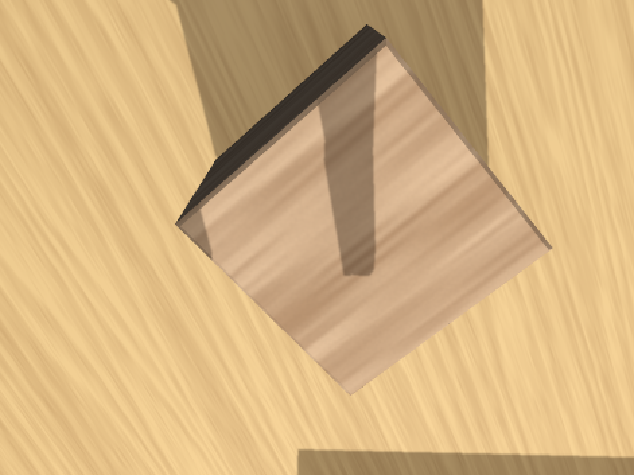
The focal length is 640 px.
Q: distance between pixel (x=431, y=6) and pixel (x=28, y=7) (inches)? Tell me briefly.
A string stretched from pixel (x=431, y=6) to pixel (x=28, y=7) would measure 3.7 inches.
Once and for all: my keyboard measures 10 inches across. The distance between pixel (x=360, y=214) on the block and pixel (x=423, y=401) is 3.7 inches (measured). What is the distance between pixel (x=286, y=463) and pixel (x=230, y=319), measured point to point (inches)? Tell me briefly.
Between pixel (x=286, y=463) and pixel (x=230, y=319), the distance is 2.1 inches.
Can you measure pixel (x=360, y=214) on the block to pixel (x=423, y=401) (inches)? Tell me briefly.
Measured point to point, pixel (x=360, y=214) on the block and pixel (x=423, y=401) are 3.7 inches apart.
